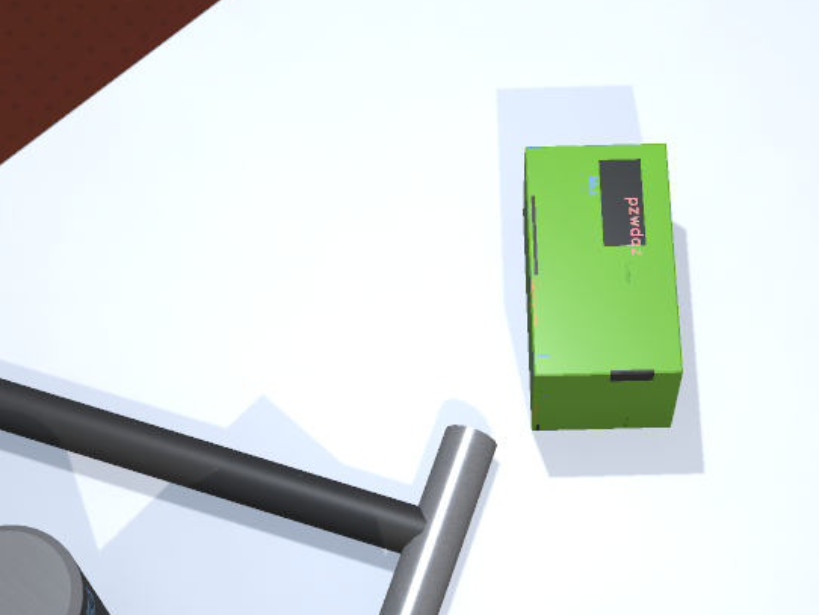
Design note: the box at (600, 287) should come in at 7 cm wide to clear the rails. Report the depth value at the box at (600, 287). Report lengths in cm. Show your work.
Physical span ≈ 7.1 cm
Endpoints: (526, 289), (675, 284)
Span in the image = √((675 - 526)² + (289 - 284)²) = 149 px
Focal length ≈ 1900 px
Distance from the camera = focal length × physical span / span in the image = 1900 × 7.1 / 149 = 90.5 cm
